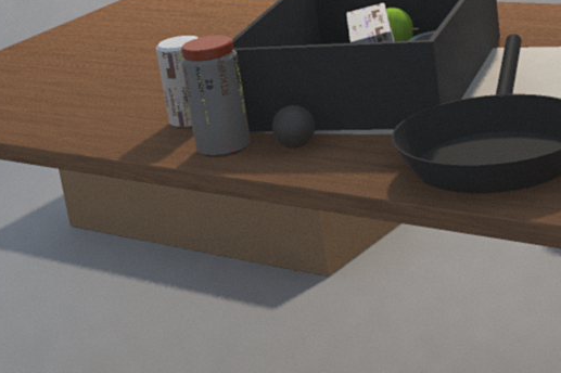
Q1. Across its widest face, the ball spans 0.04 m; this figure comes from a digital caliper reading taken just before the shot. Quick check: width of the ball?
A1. 0.04 m.

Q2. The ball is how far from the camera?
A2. Roughly 1.34 m.

